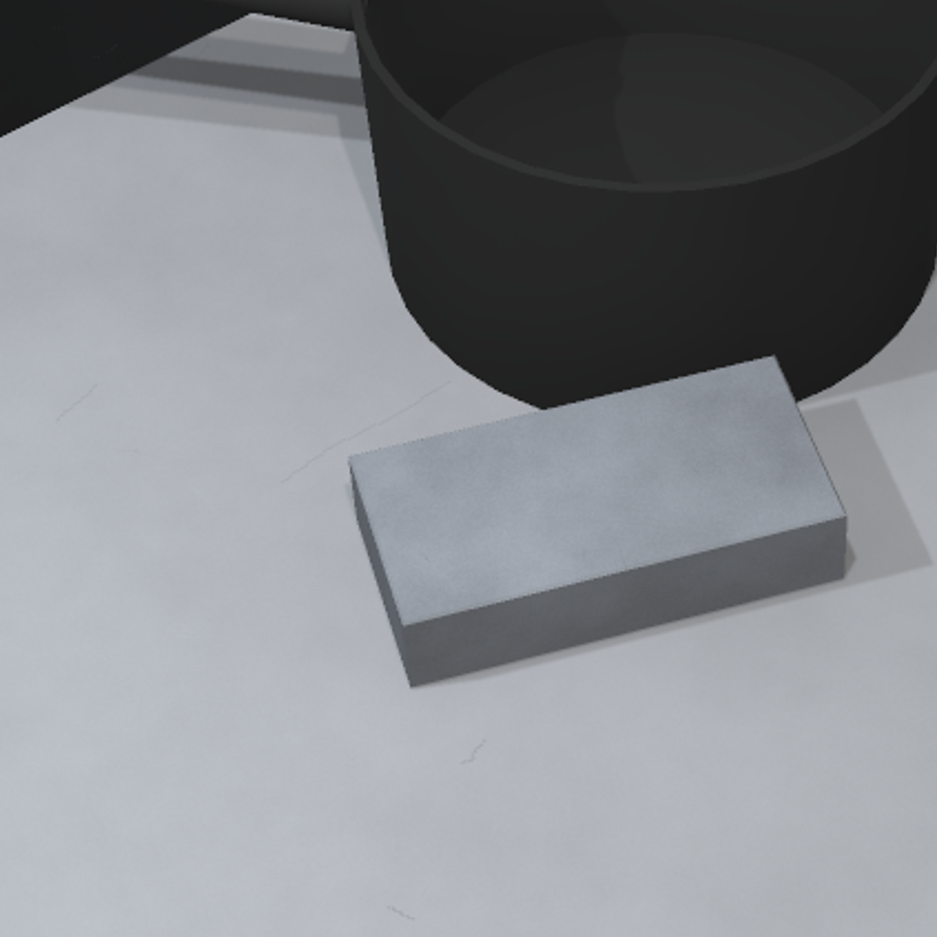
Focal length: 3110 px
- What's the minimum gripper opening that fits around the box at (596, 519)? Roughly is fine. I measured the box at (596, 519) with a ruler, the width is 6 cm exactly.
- 6 cm
